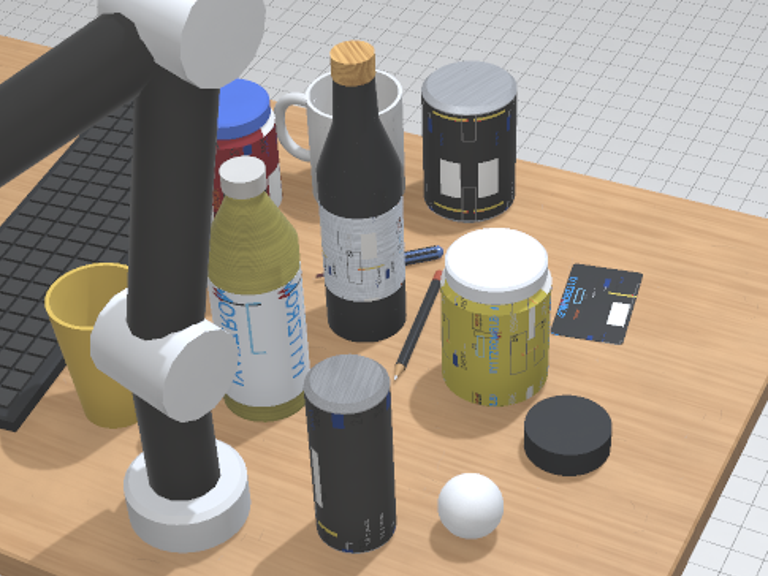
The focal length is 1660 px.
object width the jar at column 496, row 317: 7.3cm
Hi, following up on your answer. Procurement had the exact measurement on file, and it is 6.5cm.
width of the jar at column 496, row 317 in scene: 6.5cm
